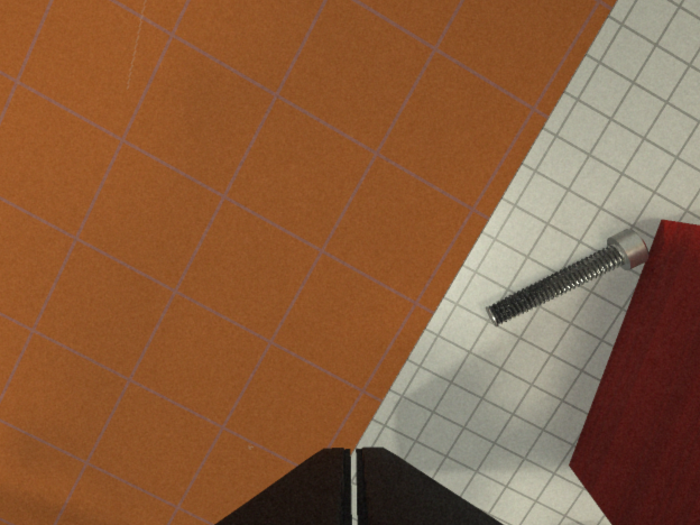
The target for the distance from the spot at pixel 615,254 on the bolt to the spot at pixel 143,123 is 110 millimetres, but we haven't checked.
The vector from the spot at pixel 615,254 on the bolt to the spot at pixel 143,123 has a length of 101 millimetres.
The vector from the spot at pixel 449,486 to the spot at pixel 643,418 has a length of 46 millimetres.
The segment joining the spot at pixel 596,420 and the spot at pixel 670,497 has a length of 27 millimetres.
